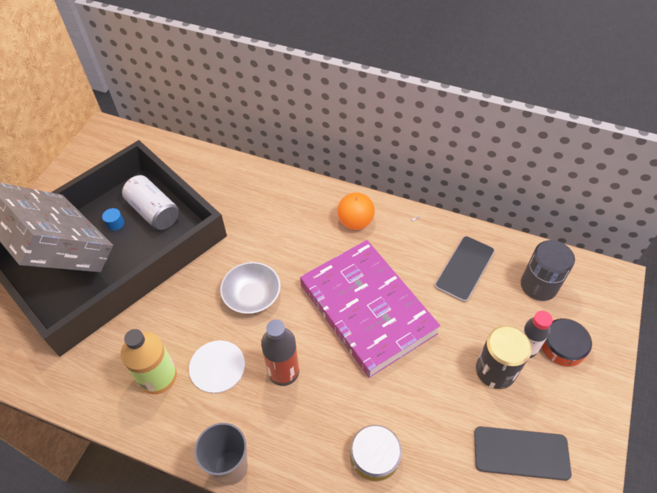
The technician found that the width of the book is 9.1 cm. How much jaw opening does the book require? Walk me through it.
True span ≈ 9.1 cm (your figure)
No estimate is needed, so the answer is 9.1 cm.
